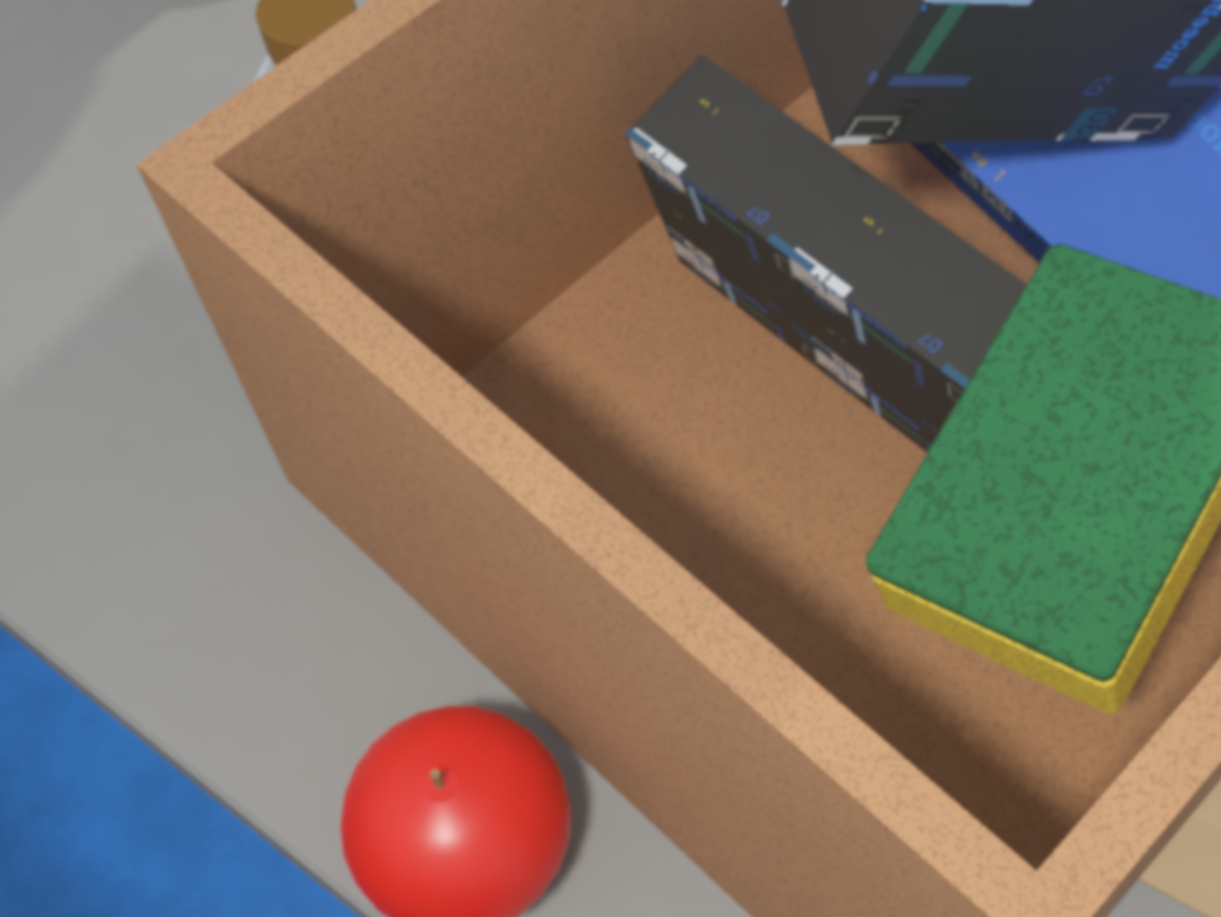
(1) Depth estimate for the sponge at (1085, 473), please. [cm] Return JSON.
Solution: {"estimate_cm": 43.4}
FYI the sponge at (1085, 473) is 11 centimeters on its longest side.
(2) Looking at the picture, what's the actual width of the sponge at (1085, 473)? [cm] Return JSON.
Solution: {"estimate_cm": 7.3}
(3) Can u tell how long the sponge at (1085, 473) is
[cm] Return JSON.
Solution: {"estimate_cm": 11}
